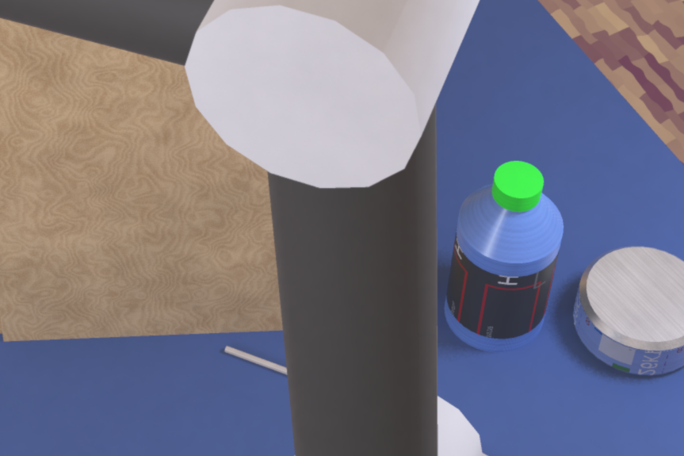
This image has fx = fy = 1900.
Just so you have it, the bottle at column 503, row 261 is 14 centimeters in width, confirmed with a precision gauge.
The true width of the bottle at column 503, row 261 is 14 centimeters.
